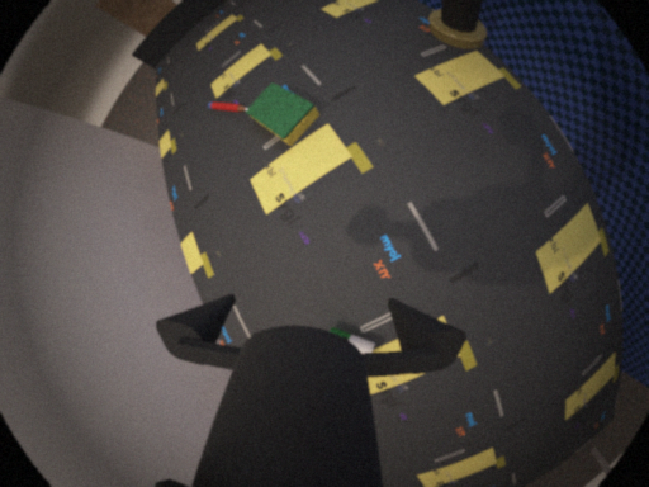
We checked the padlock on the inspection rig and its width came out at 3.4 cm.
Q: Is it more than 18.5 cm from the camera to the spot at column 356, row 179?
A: yes
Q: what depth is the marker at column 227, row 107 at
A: 28.9 cm
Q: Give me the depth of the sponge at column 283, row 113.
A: 24 cm
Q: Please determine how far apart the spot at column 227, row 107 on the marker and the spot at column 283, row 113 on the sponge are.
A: 12.6 cm
